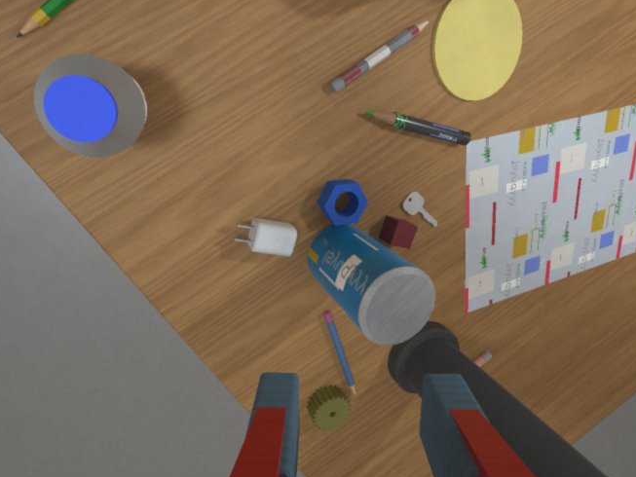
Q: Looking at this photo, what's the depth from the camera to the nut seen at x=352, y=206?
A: 0.389 meters.
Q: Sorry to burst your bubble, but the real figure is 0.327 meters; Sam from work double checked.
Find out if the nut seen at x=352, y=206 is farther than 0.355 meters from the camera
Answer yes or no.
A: No.
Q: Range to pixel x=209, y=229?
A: 0.3 meters.
